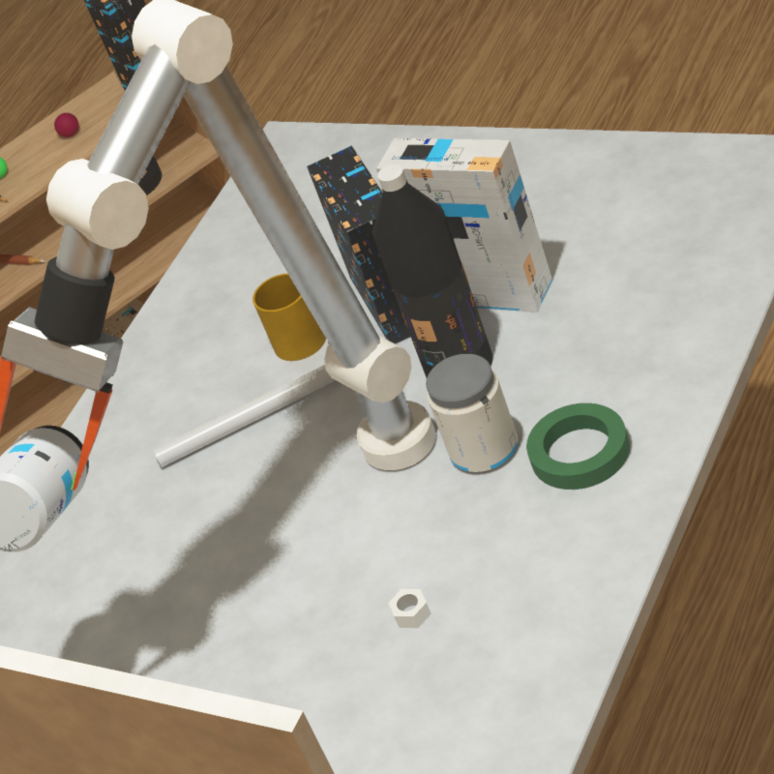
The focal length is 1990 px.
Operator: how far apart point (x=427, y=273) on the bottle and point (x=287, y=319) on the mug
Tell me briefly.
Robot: Somewhere around 0.9 ft.
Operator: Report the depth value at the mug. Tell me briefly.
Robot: 8.4 ft or so.
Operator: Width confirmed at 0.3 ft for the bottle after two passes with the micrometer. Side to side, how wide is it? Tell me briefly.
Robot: 0.3 ft wide.
